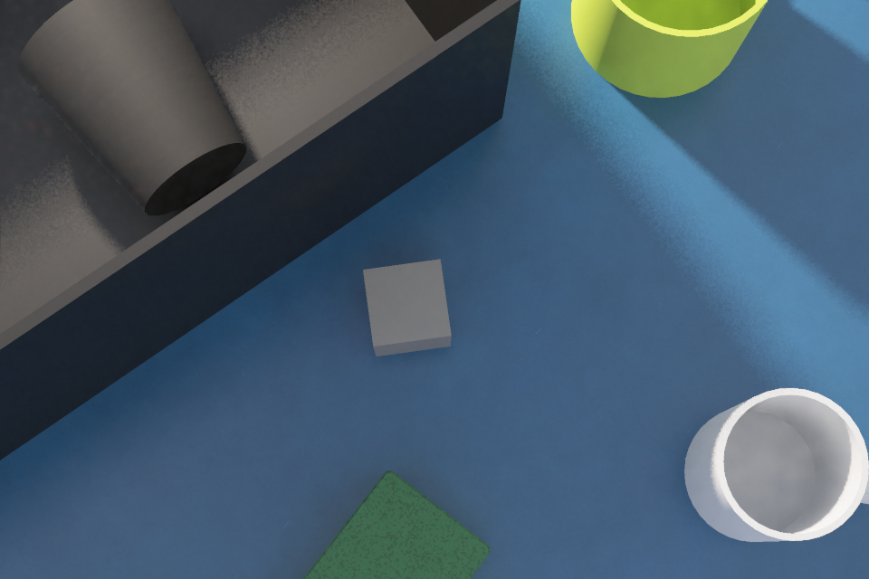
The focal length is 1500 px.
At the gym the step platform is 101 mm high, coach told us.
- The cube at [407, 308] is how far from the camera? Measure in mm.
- About 720 mm
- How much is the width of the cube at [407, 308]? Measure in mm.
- About 37 mm
